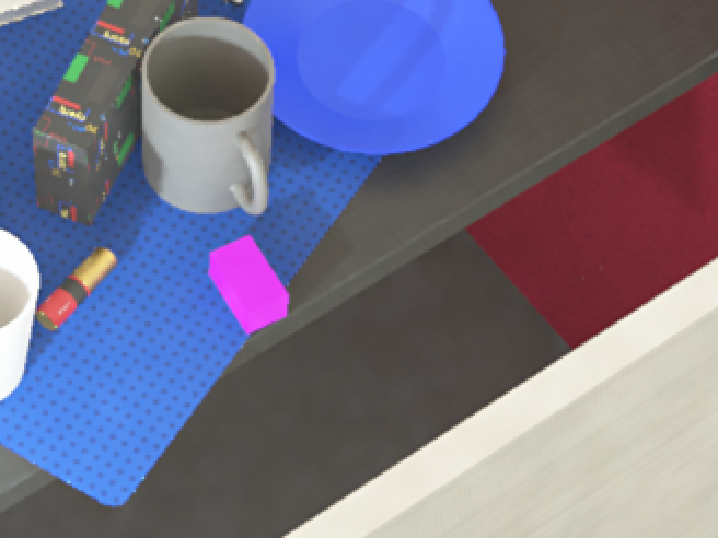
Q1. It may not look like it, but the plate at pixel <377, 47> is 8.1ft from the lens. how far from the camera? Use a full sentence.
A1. The camera sees the plate at pixel <377, 47> at a depth of 8.1ft.

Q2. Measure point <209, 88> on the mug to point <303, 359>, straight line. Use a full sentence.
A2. The 3D distance between point <209, 88> on the mug and point <303, 359> comes to 3.6ft.

